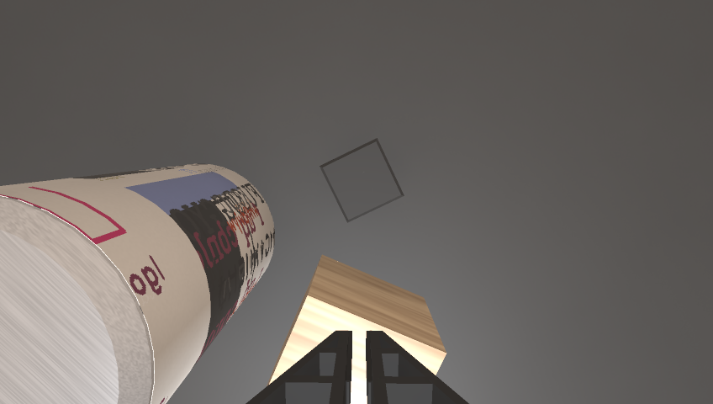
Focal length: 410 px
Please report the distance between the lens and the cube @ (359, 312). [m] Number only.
0.148
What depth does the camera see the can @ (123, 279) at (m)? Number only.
0.077
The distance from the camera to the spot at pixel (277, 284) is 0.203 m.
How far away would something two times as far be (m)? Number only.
0.406
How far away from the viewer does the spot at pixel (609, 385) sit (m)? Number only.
0.208
